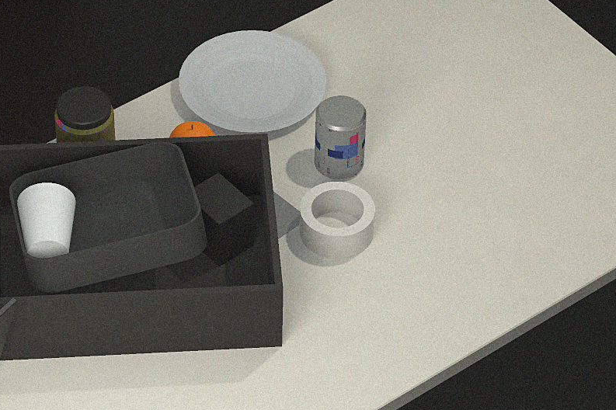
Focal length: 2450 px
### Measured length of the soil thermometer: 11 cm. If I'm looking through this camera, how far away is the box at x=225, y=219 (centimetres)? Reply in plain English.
The camera is 345 cm from the box at x=225, y=219.

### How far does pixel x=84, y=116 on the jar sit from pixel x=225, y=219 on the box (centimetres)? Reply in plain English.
28 cm or so.

